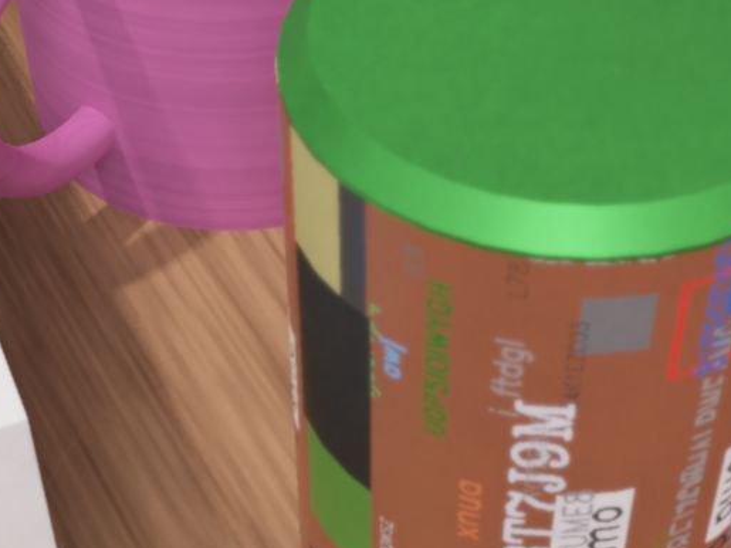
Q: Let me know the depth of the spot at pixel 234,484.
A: approx. 30 centimetres
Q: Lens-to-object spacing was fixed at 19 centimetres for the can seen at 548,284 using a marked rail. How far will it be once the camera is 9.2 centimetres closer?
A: 9.8 centimetres
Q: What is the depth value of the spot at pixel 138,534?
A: approx. 28.9 centimetres
